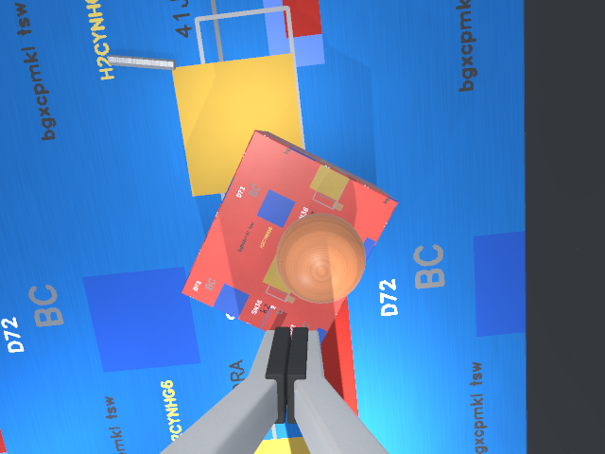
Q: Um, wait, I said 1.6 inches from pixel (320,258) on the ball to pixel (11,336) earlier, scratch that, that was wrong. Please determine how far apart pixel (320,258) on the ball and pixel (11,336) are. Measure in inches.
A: 14.1
